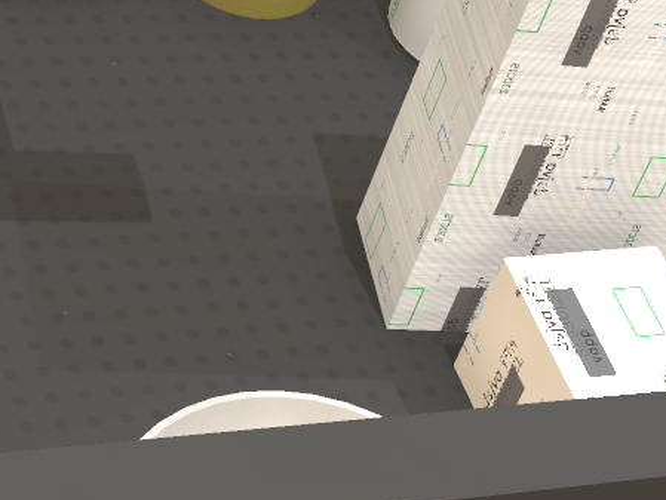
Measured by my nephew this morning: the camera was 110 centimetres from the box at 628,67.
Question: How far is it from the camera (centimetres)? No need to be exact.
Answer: No need to estimate: it's 110 centimetres.

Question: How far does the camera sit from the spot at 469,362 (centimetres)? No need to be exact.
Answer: 117 centimetres.

